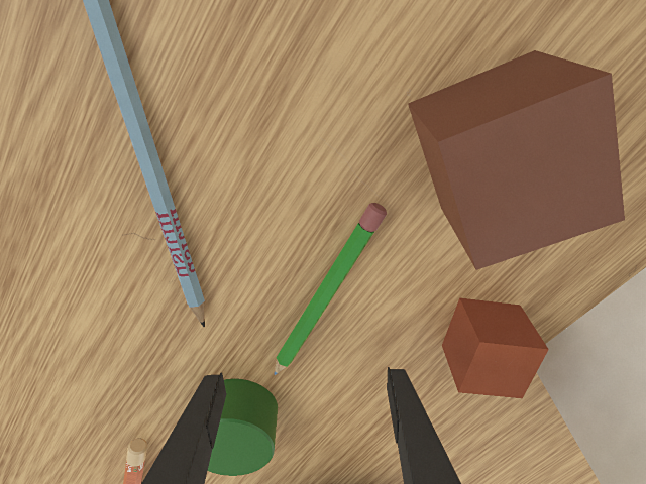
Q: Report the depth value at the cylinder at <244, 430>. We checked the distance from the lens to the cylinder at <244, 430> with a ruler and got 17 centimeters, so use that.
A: 17 centimeters
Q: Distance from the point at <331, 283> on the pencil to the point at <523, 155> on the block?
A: 7.7 centimeters
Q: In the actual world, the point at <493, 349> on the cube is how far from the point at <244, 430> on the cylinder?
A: 9.5 centimeters
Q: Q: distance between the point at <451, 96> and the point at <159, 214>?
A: 9.3 centimeters
